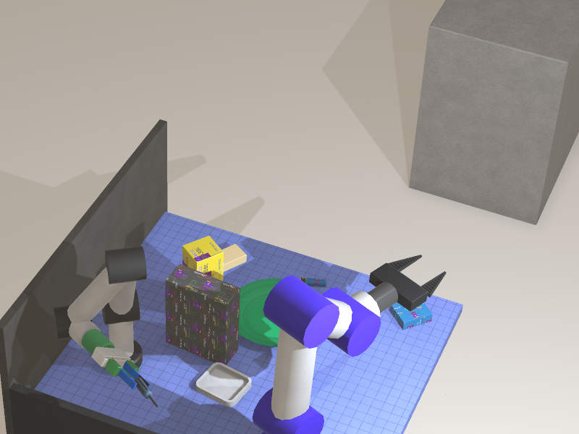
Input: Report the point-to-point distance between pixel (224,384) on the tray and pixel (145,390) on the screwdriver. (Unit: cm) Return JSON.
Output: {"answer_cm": 38}
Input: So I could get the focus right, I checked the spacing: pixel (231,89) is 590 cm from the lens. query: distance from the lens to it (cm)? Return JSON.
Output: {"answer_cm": 590}
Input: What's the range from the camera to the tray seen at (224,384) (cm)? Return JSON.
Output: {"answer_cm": 377}
